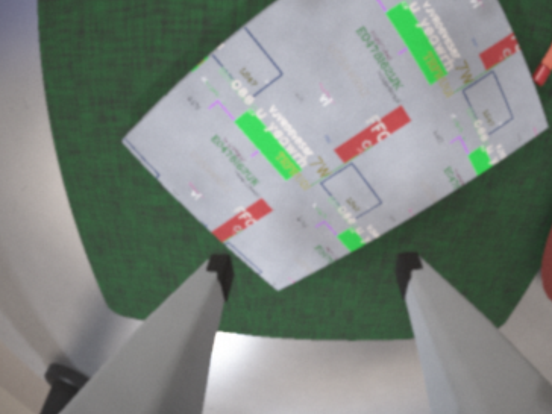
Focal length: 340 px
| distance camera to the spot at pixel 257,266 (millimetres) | 208 |
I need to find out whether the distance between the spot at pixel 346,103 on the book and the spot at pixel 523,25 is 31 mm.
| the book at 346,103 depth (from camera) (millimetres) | 148 |
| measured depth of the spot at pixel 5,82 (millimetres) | 164 |
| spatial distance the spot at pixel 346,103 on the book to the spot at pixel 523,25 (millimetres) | 106 |
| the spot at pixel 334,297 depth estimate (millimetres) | 236 |
